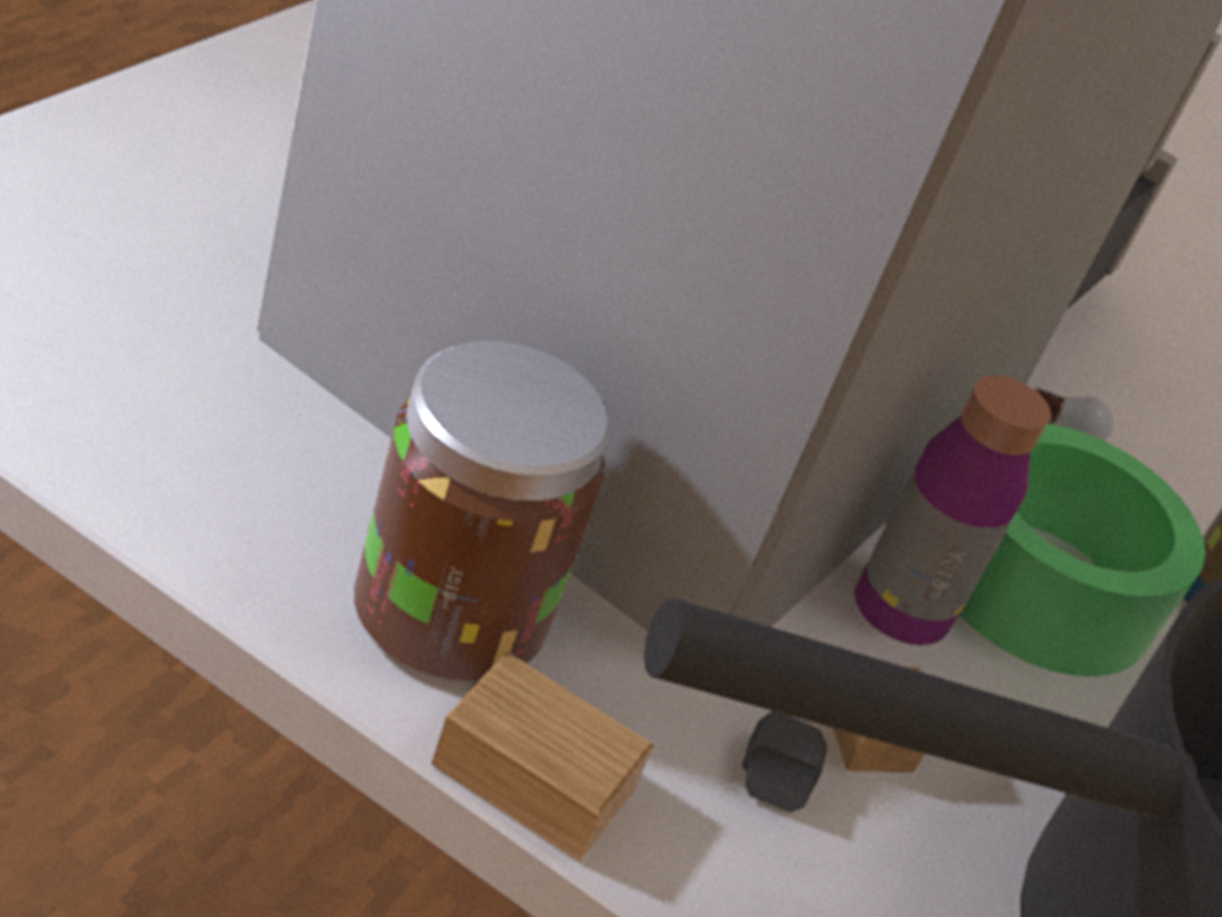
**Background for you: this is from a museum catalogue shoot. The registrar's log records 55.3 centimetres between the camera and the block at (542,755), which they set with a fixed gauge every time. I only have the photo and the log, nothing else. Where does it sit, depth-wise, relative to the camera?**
55.3 centimetres.

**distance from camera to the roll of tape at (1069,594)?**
67.3 centimetres.

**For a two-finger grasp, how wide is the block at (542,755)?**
6.1 centimetres.

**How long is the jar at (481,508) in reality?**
11.6 centimetres.

